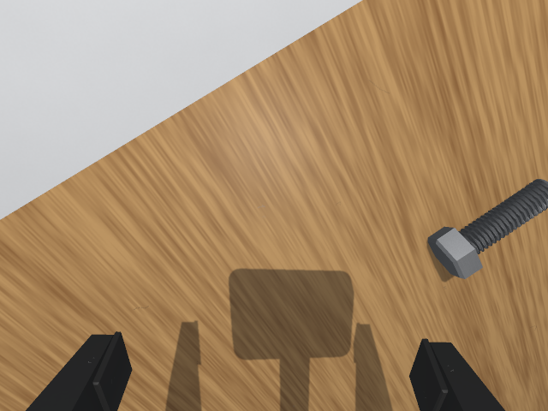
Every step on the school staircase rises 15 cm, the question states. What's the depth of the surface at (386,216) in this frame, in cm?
20
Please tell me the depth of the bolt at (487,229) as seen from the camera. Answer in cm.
20
